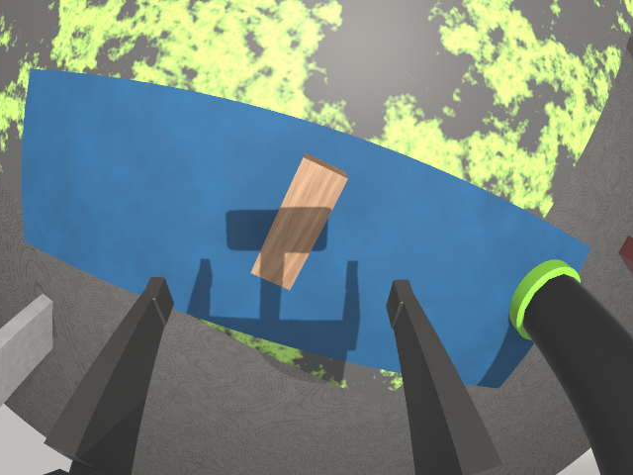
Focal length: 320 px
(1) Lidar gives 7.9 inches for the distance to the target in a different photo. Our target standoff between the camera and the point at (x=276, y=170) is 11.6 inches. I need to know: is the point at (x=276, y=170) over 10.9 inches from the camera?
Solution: No.
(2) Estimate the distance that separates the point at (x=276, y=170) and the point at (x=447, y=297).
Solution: My estimate is 7.6 inches.
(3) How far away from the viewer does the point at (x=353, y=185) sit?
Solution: Somewhere near 9.5 inches.
